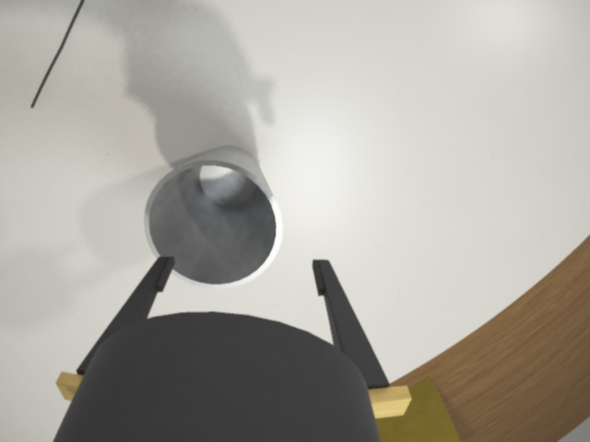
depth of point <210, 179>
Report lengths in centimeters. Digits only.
27.7
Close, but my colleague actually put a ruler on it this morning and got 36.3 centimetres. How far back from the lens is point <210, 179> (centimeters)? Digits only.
36.3
